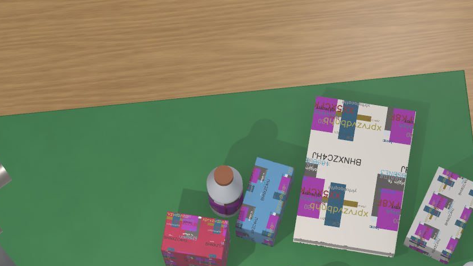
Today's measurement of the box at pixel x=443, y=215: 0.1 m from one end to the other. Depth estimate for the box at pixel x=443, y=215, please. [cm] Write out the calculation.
Actual span = 10.0 cm (as stated)
Opposite edges: (425, 254), (461, 176)
Span in the image = sqrt((461 - 425)^2 + (254 - 176)^2) = 86 px
Focal length: about 1570 px
Depth = focal length * actual span / span in the image = 1570 * 10.0 / 86 = 182.6 cm
